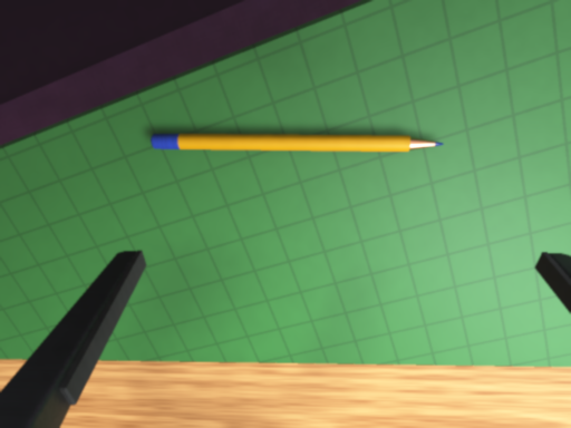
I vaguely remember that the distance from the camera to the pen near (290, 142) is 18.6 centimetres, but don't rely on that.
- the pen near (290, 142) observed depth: 17.5 centimetres
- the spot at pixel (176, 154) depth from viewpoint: 19 centimetres
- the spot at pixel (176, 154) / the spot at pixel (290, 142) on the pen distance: 6.1 centimetres
